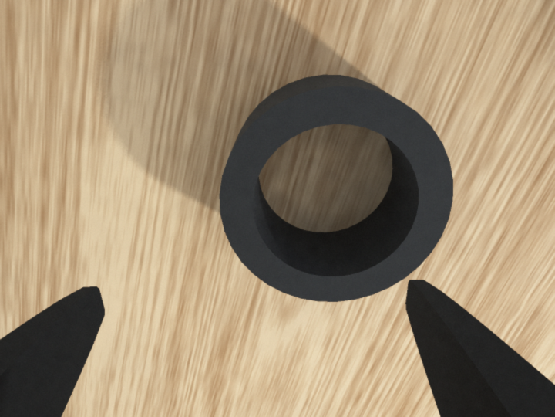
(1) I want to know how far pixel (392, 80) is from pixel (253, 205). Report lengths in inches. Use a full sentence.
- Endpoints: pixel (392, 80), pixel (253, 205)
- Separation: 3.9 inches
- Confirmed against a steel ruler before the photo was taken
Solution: Going straight from pixel (392, 80) to pixel (253, 205) covers 3.9 inches.
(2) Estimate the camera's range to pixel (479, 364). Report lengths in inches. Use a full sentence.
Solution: The z-distance from the camera to pixel (479, 364) is 2.9 inches.
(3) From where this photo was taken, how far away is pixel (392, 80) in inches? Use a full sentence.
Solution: Pixel (392, 80) sits 8.2 inches from the camera.
